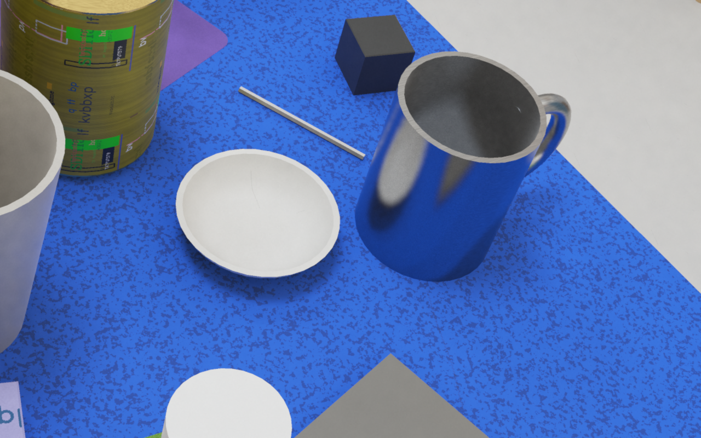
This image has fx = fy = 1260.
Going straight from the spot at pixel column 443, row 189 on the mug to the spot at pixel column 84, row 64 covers 16.4 centimetres.
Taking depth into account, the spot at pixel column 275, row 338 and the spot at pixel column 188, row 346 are 3.9 centimetres apart.
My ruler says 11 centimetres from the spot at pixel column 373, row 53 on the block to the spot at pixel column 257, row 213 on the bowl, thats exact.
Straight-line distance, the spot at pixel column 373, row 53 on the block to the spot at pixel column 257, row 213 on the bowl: 11 centimetres.
